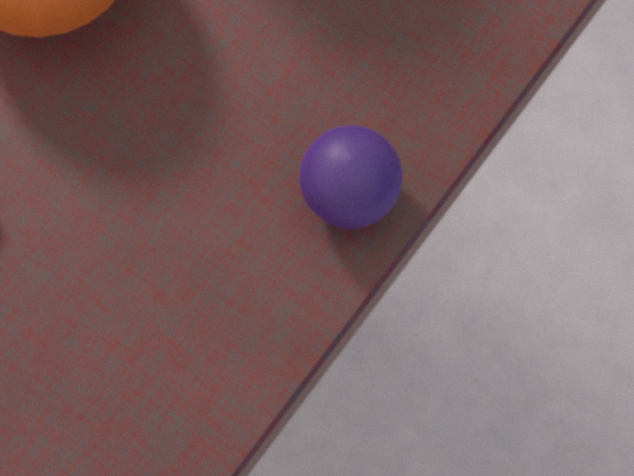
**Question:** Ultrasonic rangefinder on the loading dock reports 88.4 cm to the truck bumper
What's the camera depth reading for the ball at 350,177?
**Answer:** Around 67 cm.

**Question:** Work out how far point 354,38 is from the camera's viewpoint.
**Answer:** It's about 72.7 cm away.

